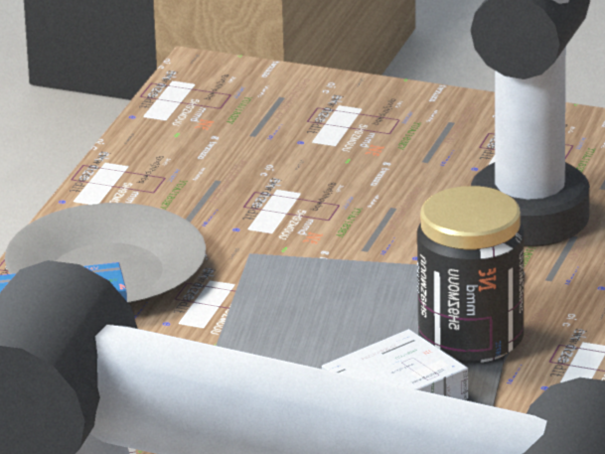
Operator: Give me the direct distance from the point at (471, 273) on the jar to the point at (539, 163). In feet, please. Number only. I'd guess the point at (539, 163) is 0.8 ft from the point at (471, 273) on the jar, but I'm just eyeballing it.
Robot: 0.7
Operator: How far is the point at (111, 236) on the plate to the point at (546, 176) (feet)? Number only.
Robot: 1.2
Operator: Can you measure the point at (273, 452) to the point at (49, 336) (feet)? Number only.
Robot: 0.5
